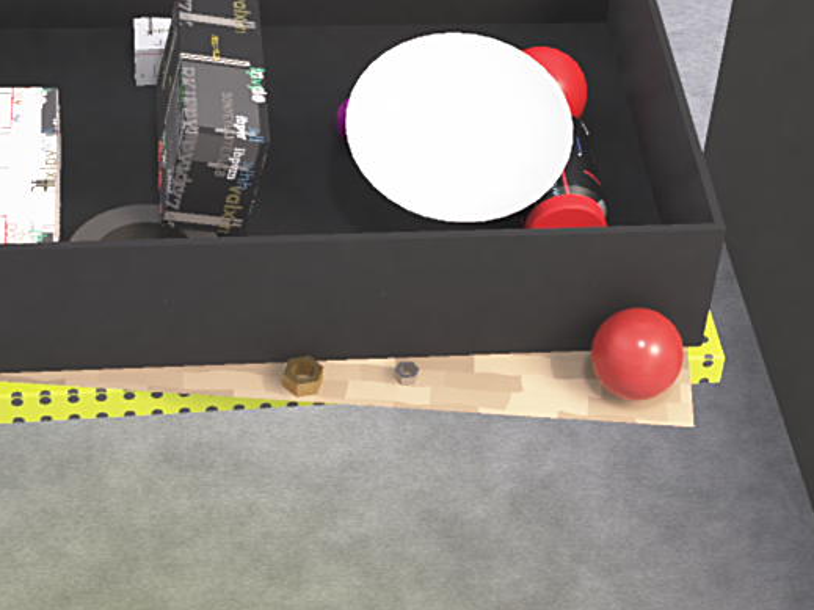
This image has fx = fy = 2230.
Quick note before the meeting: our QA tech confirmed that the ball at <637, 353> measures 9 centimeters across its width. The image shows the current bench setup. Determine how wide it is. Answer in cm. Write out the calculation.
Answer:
Actual size = 9.0 cm, as given
There's nothing to calculate: the width is 9.0 cm.
